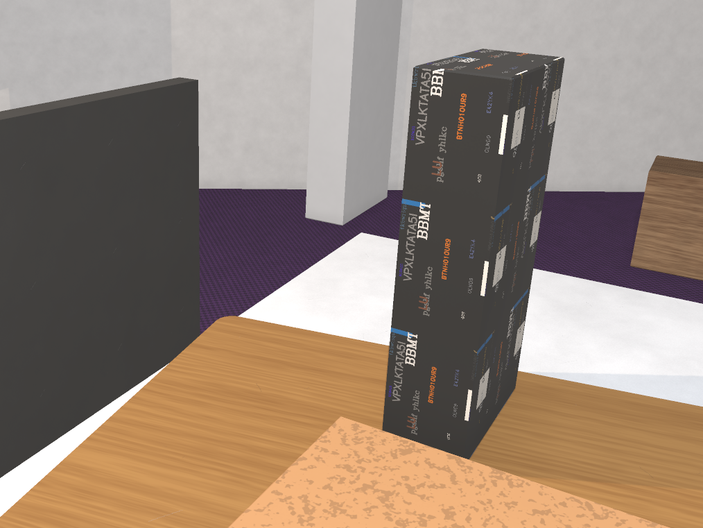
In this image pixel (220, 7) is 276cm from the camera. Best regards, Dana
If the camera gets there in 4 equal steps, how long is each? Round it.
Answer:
69cm
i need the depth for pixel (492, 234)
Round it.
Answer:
Approx. 30cm
